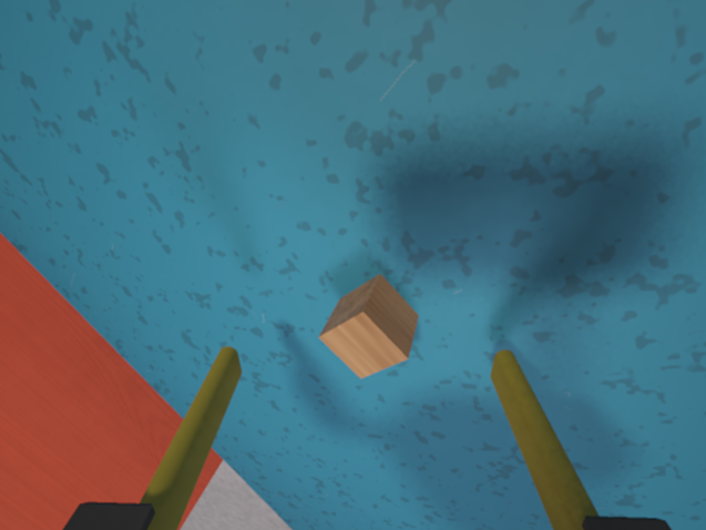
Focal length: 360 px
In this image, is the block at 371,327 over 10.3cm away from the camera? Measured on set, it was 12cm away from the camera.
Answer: Yes
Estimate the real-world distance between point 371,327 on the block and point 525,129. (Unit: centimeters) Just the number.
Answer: 7.4
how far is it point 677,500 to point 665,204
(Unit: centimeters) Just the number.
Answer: 13.9
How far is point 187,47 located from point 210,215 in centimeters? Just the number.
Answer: 6
